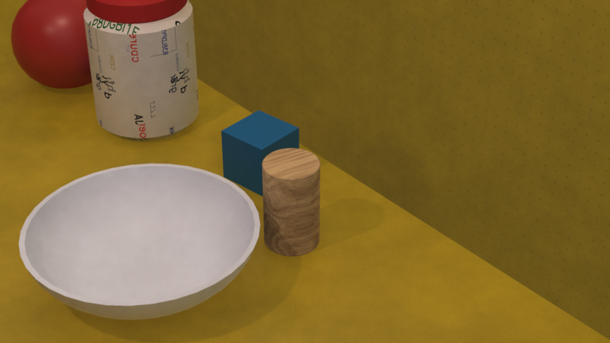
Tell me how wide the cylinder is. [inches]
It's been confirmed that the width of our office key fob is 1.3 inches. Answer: In reality, the cylinder is 1.2 inches wide.
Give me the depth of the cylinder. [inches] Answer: The cylinder sits 22.3 inches from the camera.
